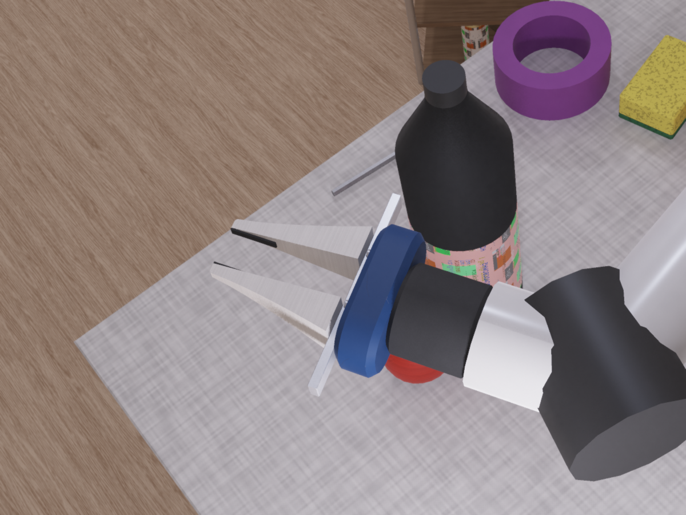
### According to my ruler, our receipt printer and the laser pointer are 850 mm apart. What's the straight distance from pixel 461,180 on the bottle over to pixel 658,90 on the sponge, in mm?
about 363 mm

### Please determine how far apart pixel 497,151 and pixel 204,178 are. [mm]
about 1568 mm

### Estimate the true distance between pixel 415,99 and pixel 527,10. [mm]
about 144 mm

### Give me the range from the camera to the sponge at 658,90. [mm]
about 1090 mm

